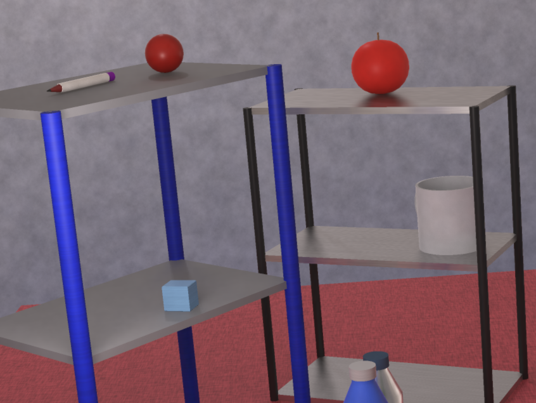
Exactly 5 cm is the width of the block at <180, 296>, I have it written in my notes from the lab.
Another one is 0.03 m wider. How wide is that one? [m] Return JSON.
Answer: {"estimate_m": 0.08}
